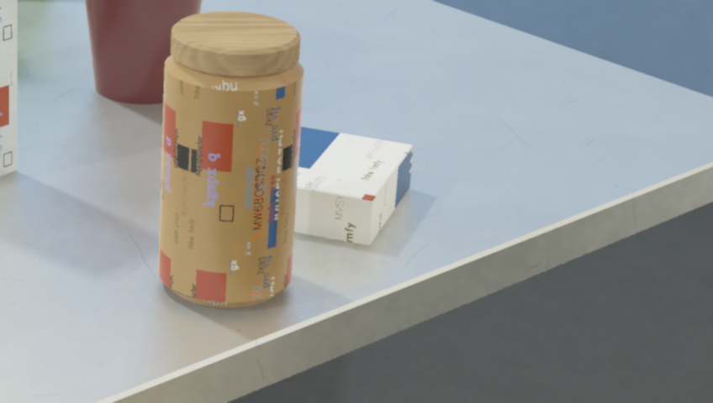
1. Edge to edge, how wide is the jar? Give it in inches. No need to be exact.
3 inches.
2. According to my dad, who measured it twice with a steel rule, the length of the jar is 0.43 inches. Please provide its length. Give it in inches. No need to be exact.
0.43 inches can't be right. It looks like about 6 inches.
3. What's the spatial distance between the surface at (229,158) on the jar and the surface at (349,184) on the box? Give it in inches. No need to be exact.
6 inches.
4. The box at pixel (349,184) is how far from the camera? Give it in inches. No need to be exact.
44 inches.
